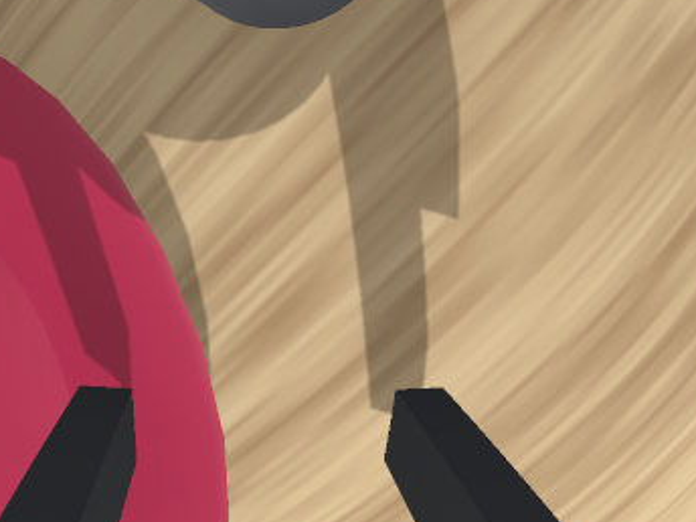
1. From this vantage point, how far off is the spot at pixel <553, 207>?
About 12.6 cm.
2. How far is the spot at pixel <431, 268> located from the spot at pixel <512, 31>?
About 6.7 cm.
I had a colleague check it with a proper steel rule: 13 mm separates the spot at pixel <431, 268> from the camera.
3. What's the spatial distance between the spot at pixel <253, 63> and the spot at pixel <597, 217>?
About 10 cm.
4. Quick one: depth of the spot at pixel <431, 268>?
About 12.8 cm, going by the photo. Is 13 mm a typo?
